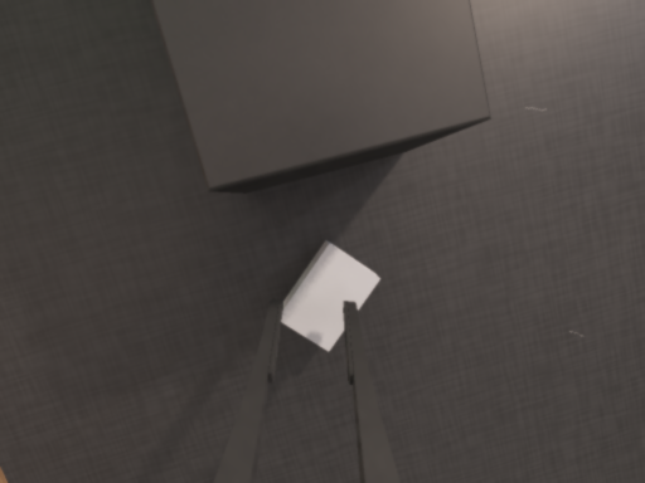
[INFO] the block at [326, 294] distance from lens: 0.167 metres
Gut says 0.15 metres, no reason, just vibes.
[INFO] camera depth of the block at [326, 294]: 0.167 metres
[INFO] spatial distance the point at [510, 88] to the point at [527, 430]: 0.189 metres
